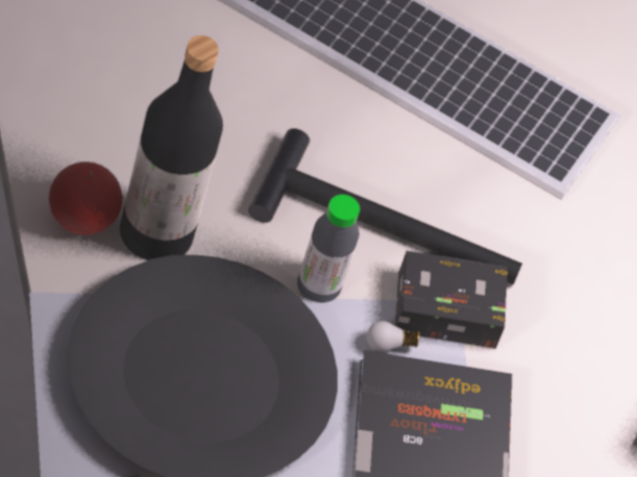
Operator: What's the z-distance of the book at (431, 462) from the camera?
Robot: approx. 3.27 meters
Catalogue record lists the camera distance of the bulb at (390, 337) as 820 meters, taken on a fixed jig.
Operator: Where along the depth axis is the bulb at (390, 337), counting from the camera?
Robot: Roughly 3.34 meters. The 820 meters figure must have the wrong number or unit.
